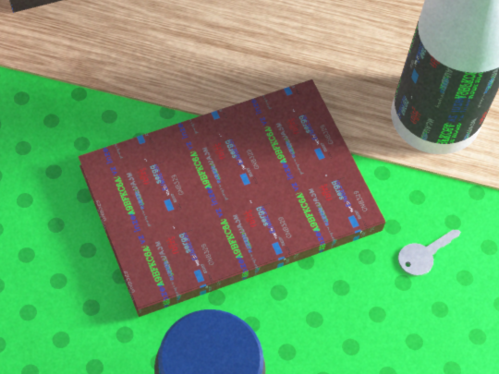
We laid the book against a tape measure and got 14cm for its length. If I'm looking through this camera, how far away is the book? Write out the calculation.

Real size = 14.0 cm, as given
Opposite edges: (107, 237), (349, 151)
Size in the image = sqrt((349 - 107)^2 + (237 - 151)^2) = 257 px
Focal length ≈ 1180 px
Depth = focal length * real size / size in the image = 1180 * 14.0 / 257 = 64.3 cm
